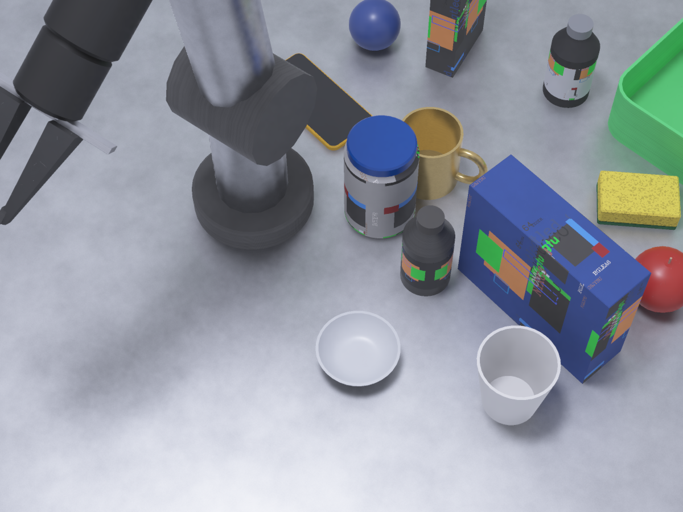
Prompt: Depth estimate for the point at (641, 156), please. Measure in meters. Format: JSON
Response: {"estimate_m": 1.5}

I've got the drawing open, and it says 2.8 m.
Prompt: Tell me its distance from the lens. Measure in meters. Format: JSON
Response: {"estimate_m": 2.8}

